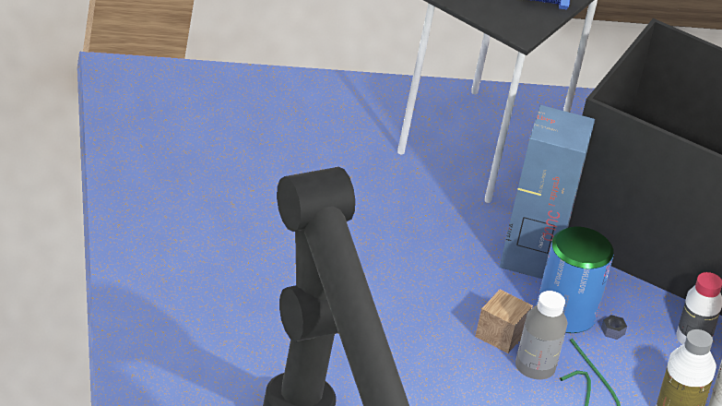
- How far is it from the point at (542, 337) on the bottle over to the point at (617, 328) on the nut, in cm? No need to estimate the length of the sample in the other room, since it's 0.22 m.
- roughly 15 centimetres
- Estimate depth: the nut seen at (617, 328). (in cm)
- Close to 440 centimetres.
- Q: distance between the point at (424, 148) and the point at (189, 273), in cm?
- approx 41 centimetres
